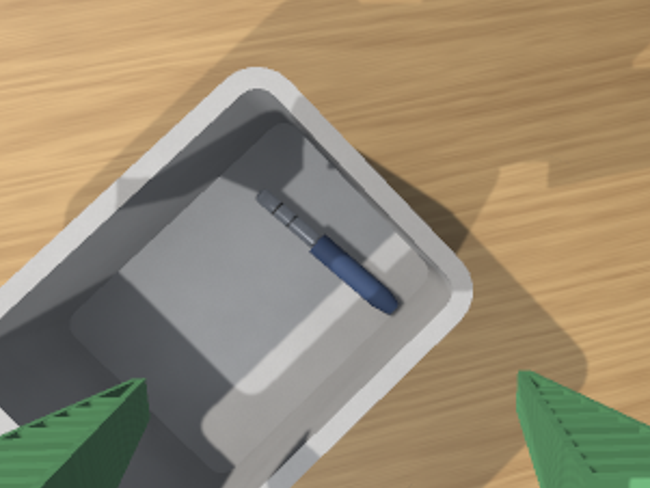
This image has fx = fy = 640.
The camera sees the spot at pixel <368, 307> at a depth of 26.1 centimeters.
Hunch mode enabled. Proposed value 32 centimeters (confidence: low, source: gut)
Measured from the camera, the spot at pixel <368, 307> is 26.1 centimeters away.
